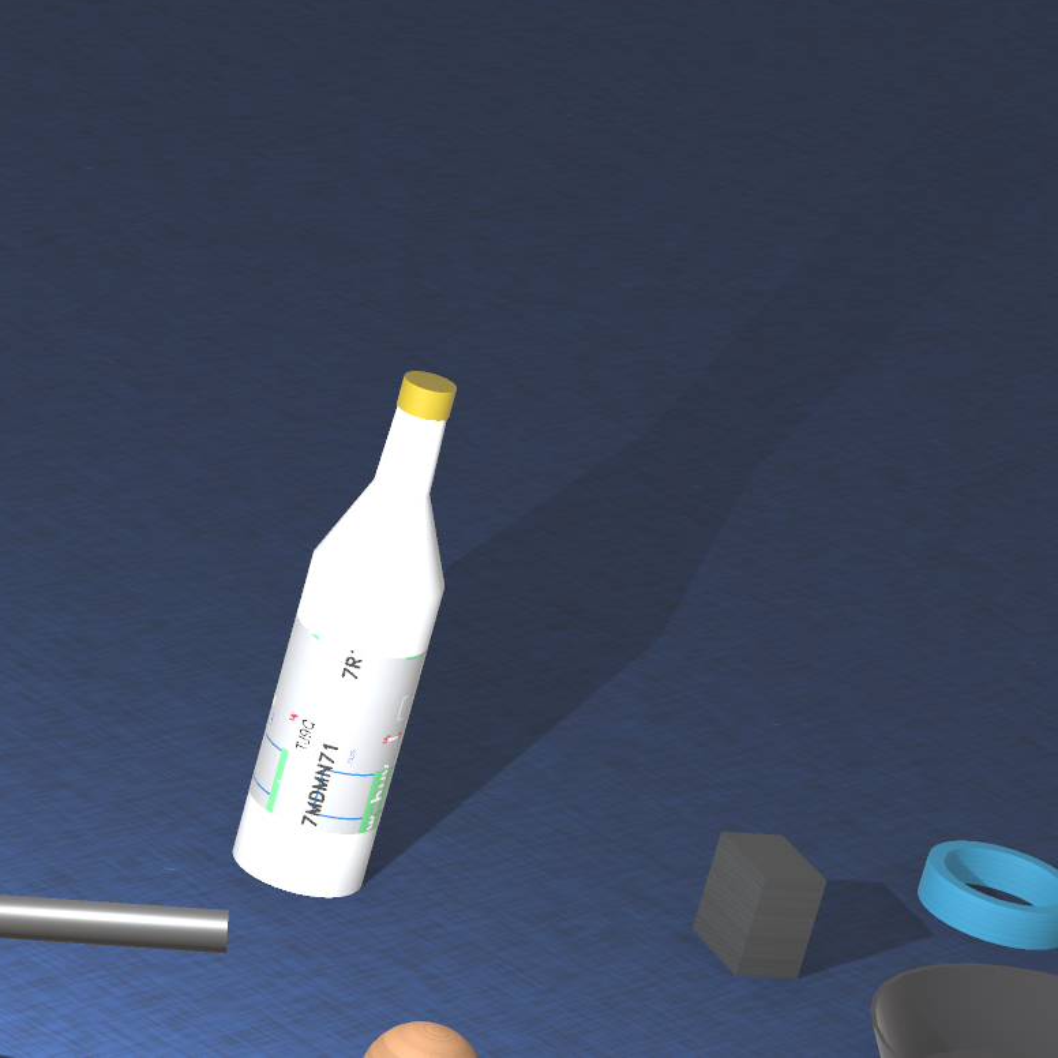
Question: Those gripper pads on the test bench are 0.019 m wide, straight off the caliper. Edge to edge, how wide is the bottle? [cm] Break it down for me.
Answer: Depth ≈ 362.8 cm
Edge pixels: (296, 614), (426, 650)
Span in the image = √((426 − 296)² + (650 − 614)²) = 135 px
Focal length ≈ 6510 px
Physical span = depth × span in the image ÷ focal length = 362.8 × 135 ÷ 6510 = 7.5 cm
